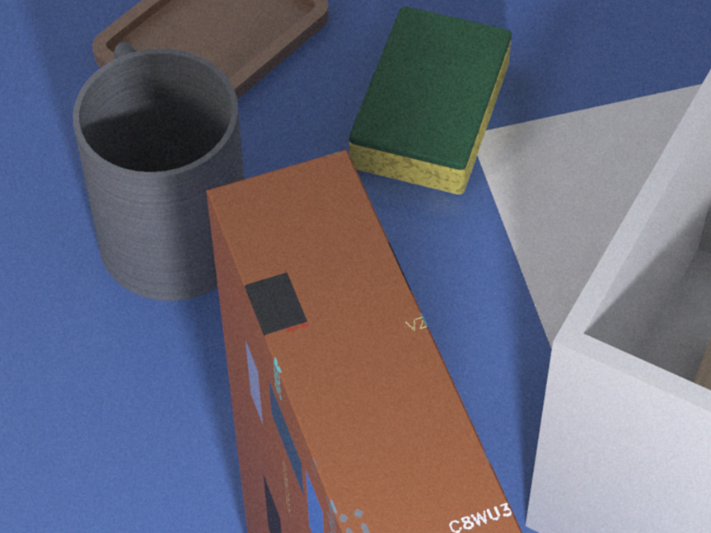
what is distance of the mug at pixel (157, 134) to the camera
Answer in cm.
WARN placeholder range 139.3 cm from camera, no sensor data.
100.1
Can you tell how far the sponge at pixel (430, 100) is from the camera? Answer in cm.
103.1
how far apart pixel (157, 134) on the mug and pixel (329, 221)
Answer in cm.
37.1
